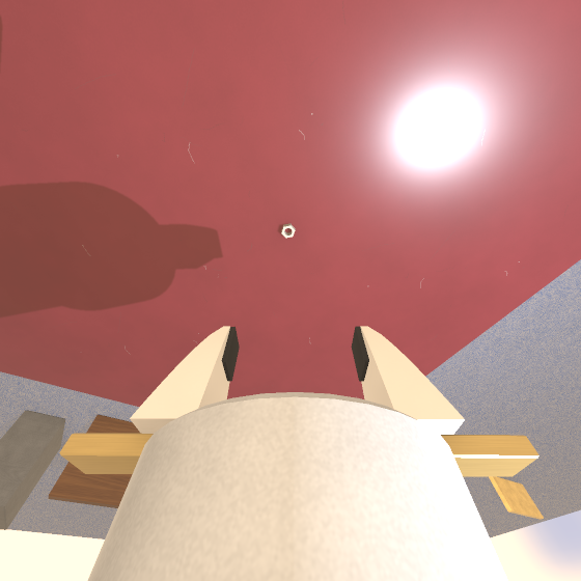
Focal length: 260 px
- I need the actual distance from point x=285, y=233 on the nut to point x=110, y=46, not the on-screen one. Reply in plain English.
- approx 150 mm
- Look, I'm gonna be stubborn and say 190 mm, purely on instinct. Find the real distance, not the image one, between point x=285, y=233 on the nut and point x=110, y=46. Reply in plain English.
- About 150 mm.
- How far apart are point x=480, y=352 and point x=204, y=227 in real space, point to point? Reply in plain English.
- My estimate is 1593 mm.
